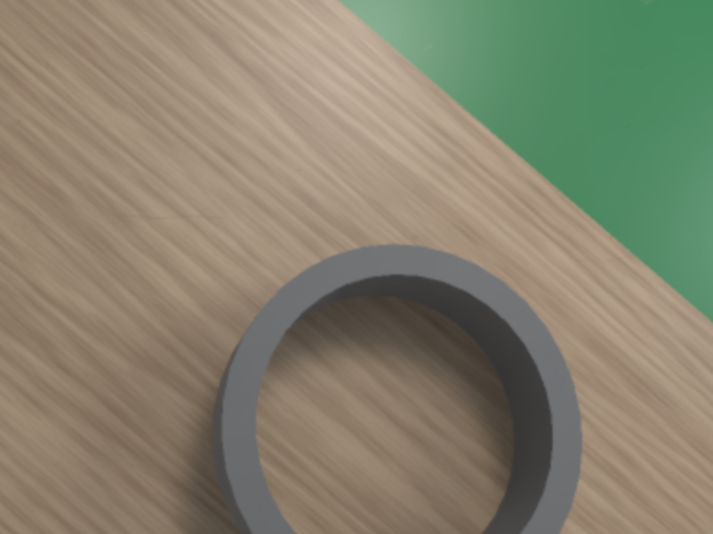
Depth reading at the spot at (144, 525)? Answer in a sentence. It's roughly 22.3 centimetres from the lens.
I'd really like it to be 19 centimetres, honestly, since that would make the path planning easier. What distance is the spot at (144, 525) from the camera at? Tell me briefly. 22.3 centimetres from the camera.
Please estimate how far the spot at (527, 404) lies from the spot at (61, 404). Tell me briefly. approx 12.2 centimetres
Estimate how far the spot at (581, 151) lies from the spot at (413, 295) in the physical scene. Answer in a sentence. It's about 7.8 centimetres.
